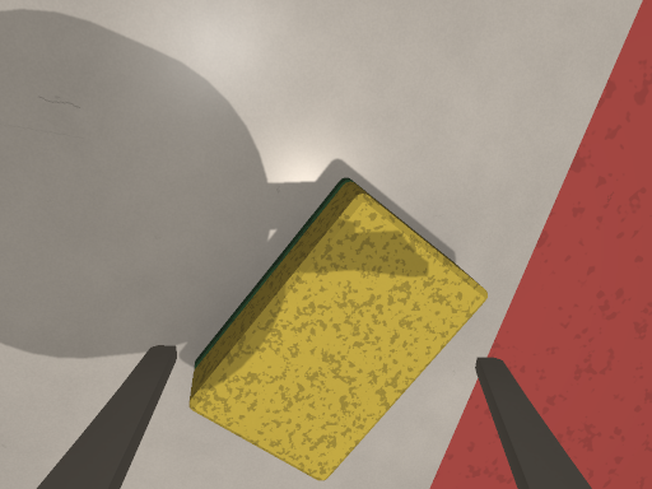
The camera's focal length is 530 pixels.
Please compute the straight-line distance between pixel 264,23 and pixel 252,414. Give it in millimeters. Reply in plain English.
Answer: The straight-line distance between pixel 264,23 and pixel 252,414 is 119 mm.
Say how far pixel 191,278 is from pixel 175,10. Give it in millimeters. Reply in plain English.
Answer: Between pixel 191,278 and pixel 175,10, the distance is 82 mm.
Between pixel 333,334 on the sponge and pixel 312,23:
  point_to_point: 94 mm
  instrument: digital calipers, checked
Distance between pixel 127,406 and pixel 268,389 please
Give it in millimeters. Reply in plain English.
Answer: The Euclidean distance from pixel 127,406 to pixel 268,389 measures 65 mm.
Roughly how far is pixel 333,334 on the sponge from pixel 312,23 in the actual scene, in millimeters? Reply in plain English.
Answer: In the real scene, pixel 333,334 on the sponge and pixel 312,23 are separated by 94 mm, point to point.
